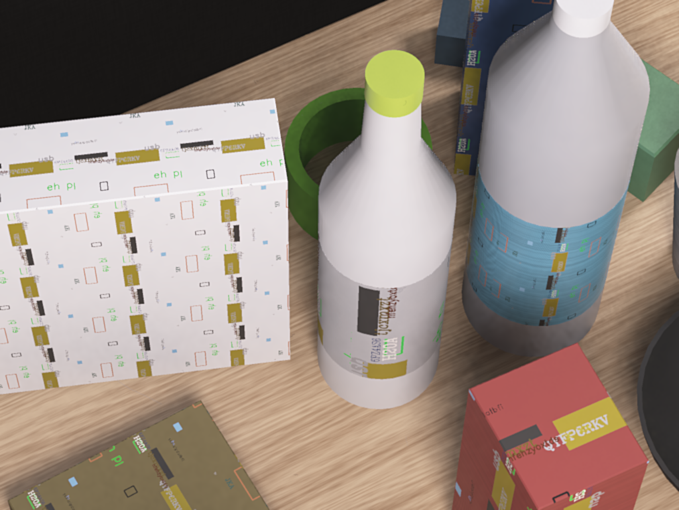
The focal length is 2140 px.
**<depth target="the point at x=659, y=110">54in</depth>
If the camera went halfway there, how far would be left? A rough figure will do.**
27in

